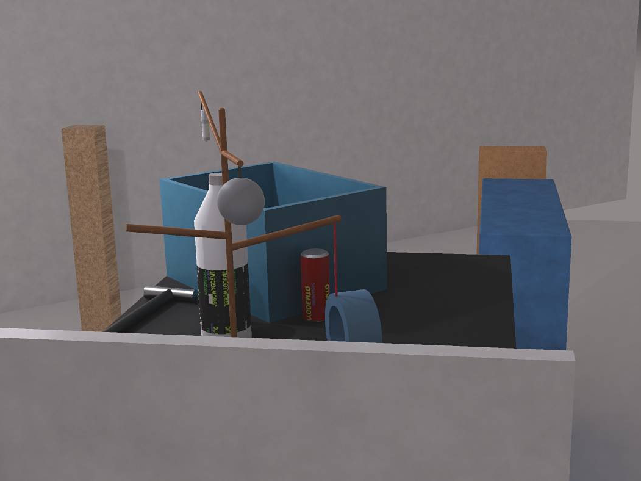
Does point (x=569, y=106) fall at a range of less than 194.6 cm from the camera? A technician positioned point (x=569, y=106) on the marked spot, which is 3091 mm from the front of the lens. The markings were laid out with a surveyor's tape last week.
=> no
